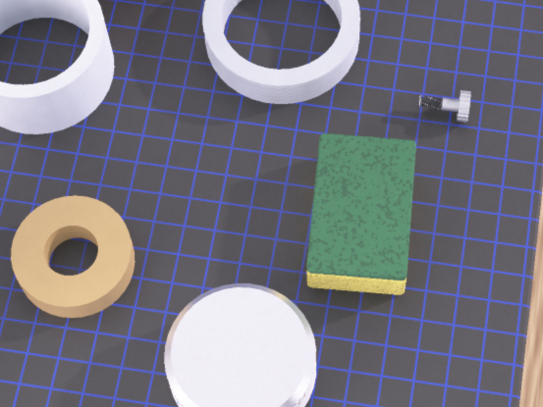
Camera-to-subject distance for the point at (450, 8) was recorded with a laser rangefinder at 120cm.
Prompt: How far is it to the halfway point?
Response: 60cm

